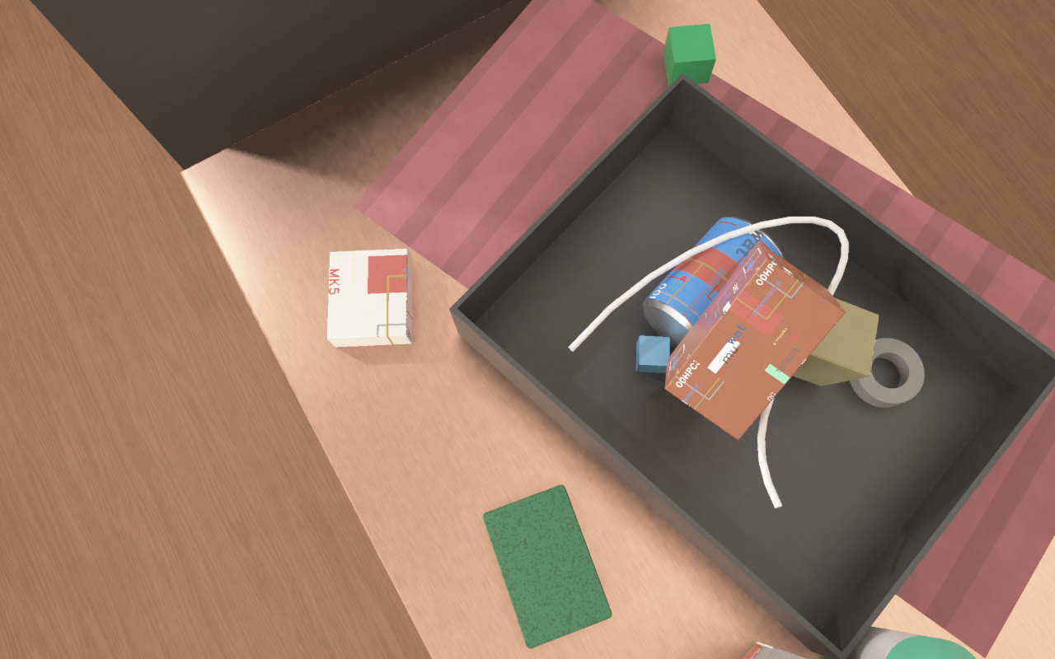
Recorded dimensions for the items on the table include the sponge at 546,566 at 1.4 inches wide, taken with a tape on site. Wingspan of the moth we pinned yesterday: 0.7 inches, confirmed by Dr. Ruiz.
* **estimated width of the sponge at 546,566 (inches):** 1.4
